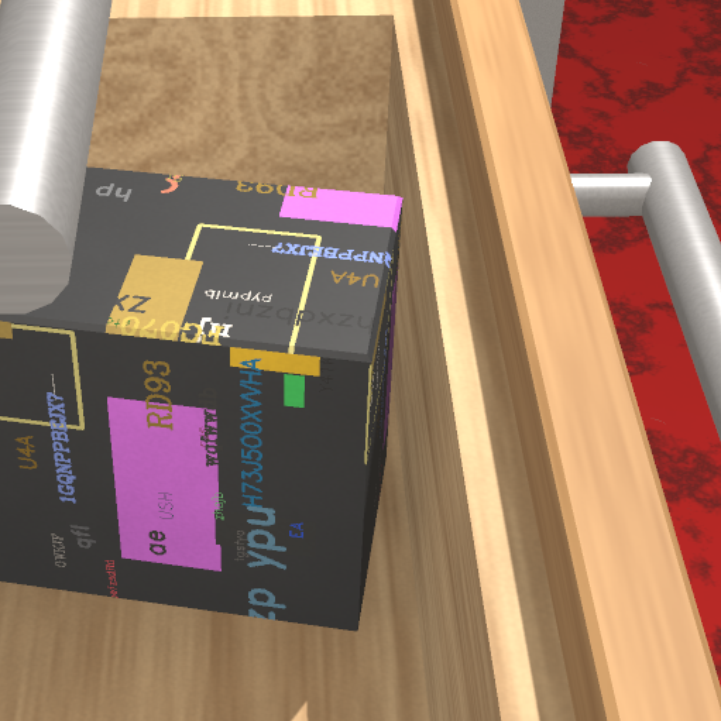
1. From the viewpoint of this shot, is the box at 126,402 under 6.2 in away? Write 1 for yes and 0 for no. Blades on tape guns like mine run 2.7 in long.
0
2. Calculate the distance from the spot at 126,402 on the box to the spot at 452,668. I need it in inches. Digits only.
2.4
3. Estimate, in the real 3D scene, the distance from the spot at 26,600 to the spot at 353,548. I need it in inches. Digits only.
2.3
